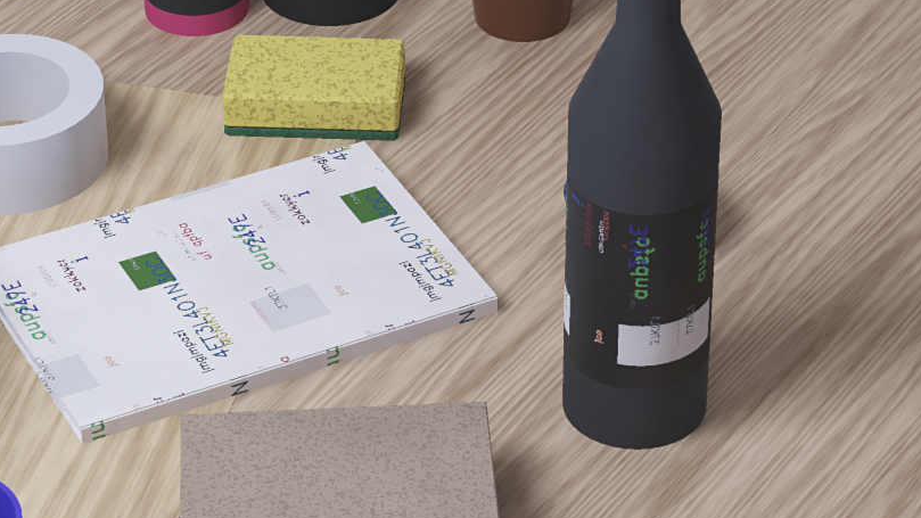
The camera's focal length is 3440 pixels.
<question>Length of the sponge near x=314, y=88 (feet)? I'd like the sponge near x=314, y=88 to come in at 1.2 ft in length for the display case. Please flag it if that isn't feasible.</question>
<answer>0.3 ft</answer>
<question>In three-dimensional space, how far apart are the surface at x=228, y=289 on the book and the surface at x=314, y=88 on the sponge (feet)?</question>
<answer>0.6 ft</answer>
